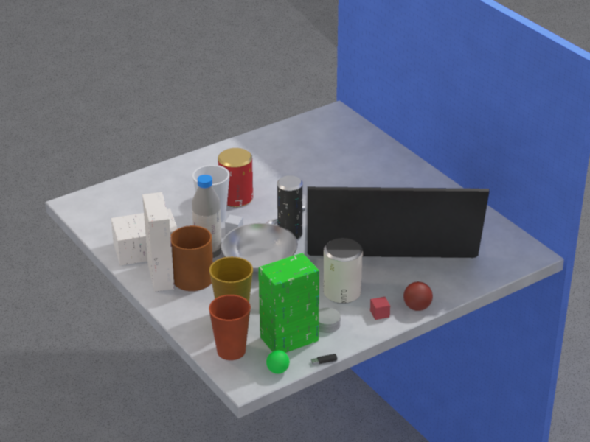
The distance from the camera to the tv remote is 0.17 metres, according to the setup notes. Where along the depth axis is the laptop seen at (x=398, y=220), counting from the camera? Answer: about 2.66 metres
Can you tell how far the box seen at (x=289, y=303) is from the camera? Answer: about 2.45 metres
